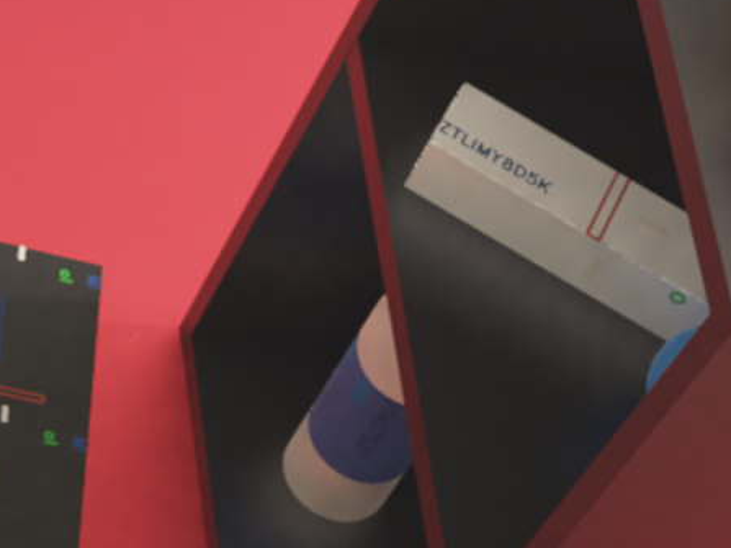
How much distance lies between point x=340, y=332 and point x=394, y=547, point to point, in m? 0.128 metres.
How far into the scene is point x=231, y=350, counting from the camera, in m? 1.707 metres.
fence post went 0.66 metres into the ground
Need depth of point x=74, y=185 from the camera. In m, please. 1.755 metres.
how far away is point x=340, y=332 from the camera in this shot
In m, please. 1.722 metres.
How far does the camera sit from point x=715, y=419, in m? 1.175 metres.
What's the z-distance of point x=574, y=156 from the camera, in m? 1.462 metres.
